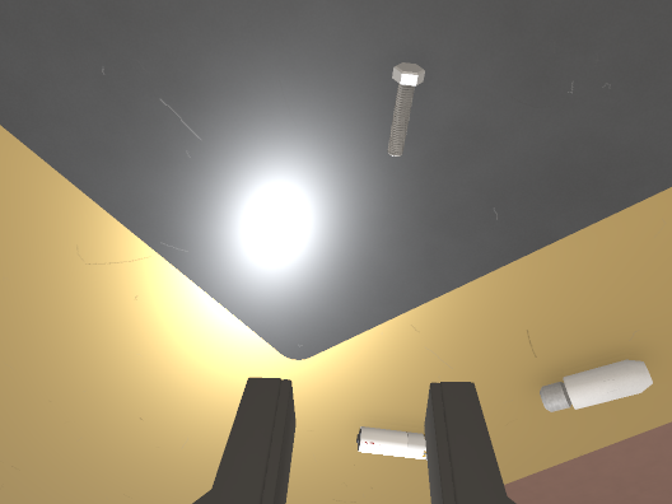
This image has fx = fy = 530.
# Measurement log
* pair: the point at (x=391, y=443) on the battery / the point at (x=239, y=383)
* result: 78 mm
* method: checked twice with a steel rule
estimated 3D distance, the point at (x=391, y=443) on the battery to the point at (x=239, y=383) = 78 mm
